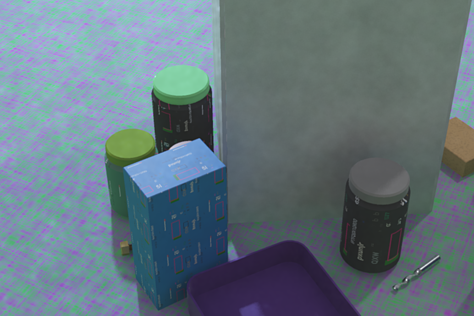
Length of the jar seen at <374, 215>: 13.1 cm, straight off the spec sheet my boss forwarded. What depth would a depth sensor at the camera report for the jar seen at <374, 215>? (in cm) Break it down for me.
Actual size = 13.1 cm (your figure)
Opposite edges: (367, 272), (381, 158)
Apparent size = sqrt((381 - 367)^2 + (272 - 158)^2) = 115 px
Focal length ≈ 840 px
Distance from the camera = focal length * actual size / apparent size = 840 * 13.1 / 115 = 95.7 cm
